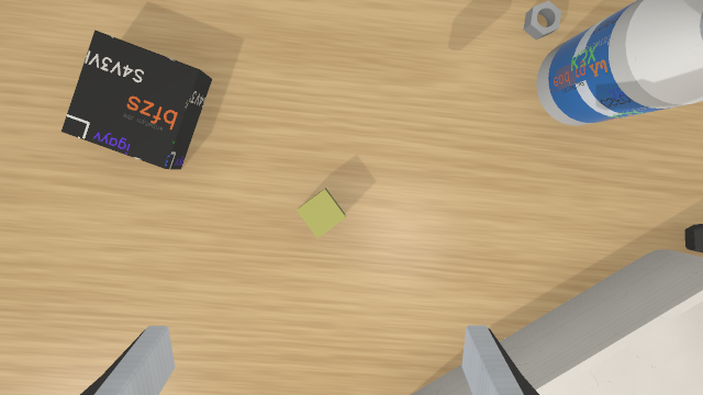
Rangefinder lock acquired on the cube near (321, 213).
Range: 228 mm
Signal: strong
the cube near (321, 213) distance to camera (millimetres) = 228
